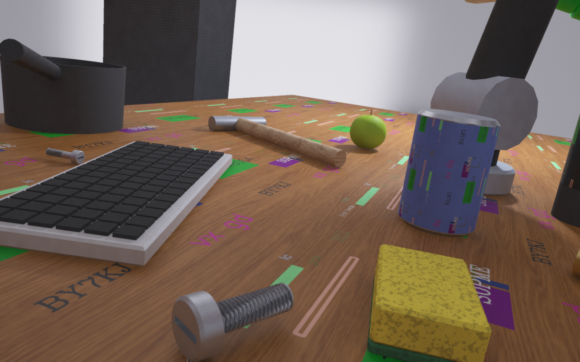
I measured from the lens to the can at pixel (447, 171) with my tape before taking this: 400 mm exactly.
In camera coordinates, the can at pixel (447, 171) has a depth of 400 mm.
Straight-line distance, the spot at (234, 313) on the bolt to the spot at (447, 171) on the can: 257 mm.
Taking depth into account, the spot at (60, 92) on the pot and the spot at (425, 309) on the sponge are 577 mm apart.
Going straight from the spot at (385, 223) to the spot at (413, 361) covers 213 mm.
